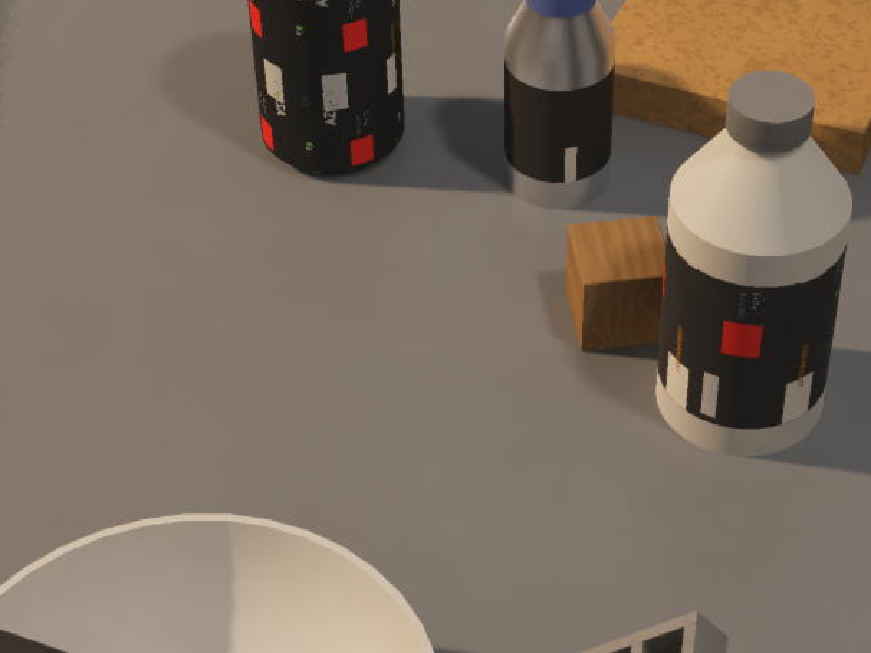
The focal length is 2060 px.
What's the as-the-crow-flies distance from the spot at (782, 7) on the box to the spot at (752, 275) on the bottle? 27.6 centimeters
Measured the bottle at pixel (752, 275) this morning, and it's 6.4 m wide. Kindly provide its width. 6.4 m can't be right. It looks like about 6.4 centimeters.
